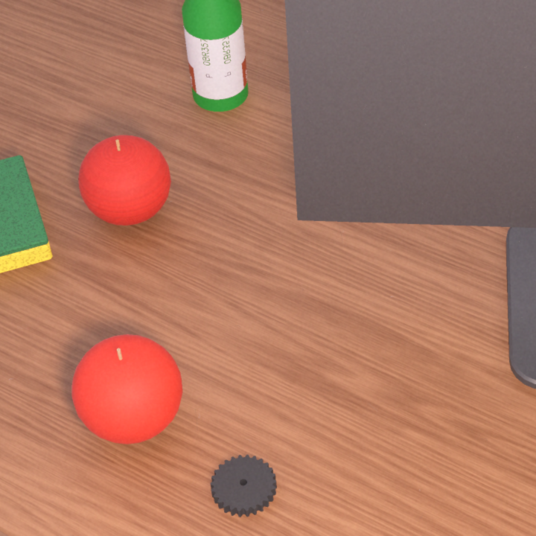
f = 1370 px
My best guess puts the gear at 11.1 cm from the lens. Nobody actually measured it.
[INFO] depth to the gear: 95 cm.
